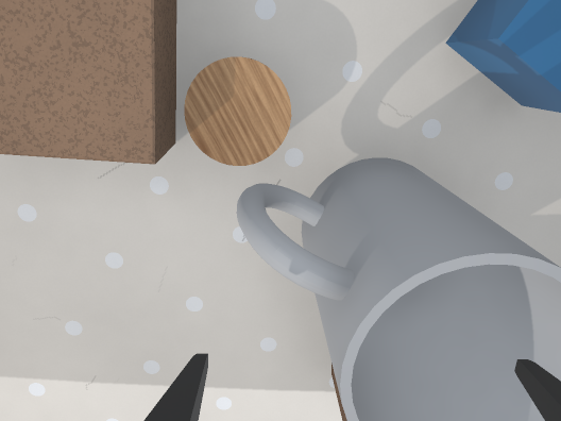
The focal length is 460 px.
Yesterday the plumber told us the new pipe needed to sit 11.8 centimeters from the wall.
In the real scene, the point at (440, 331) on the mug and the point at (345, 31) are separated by 13.5 centimeters, point to point.
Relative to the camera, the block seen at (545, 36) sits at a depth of 16.3 centimeters.
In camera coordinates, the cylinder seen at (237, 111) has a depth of 18.9 centimeters.
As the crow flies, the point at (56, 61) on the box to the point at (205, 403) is 19.5 centimeters.
